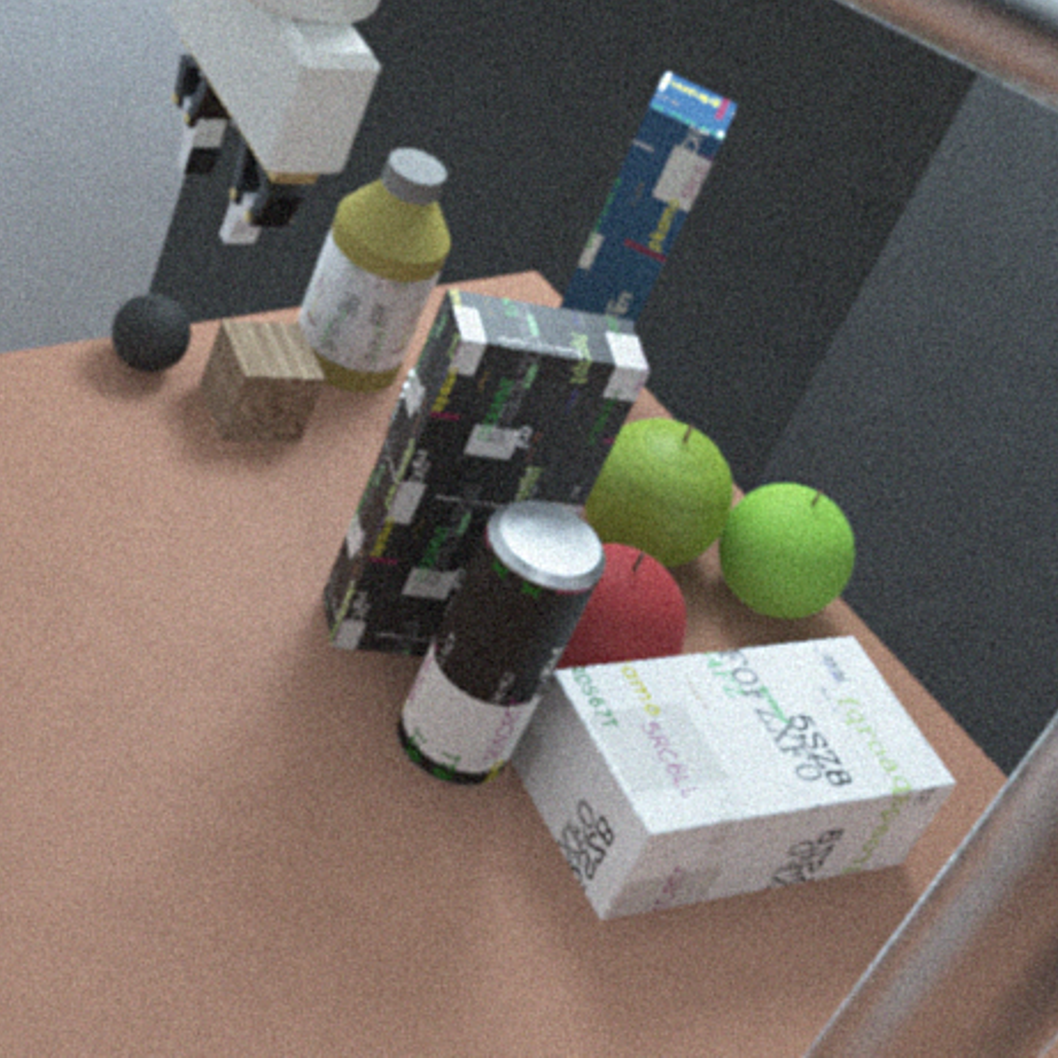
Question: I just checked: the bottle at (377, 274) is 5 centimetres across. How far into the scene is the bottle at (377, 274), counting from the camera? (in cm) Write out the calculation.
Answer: Real size: about 5.0 cm (your figure)
Endpoints: (325, 249), (430, 289)
Size in pixels = sqrt((430 - 325)^2 + (289 - 249)^2) = 112 px
Focal length: about 2340 px
Depth = focal length * real size / size in pixels = 2340 * 5.0 / 112 = 104.5 cm
